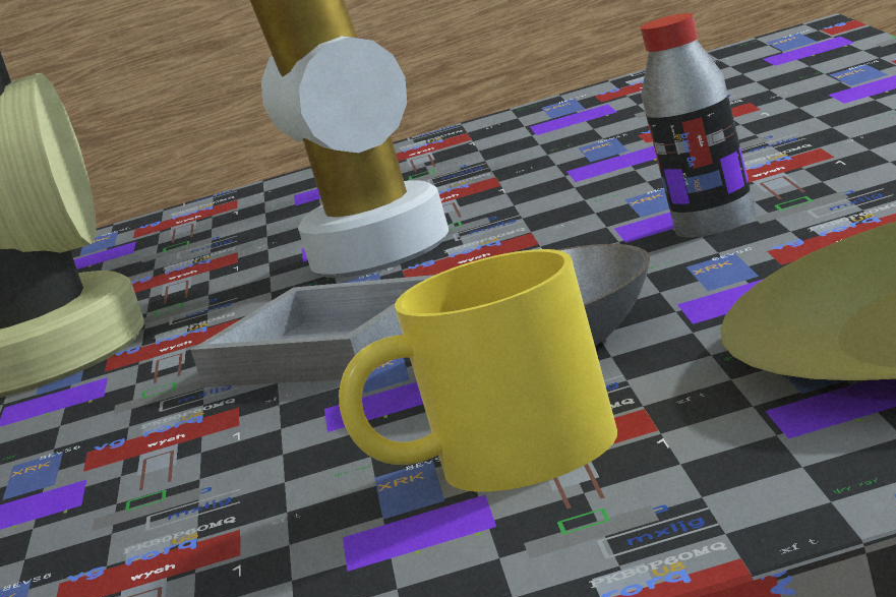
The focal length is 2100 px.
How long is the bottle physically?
About 12.3 cm, I think.

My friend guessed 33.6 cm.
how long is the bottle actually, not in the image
I make the bottle about 12.3 cm.

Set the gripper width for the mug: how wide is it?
Approximately 11.1 cm.

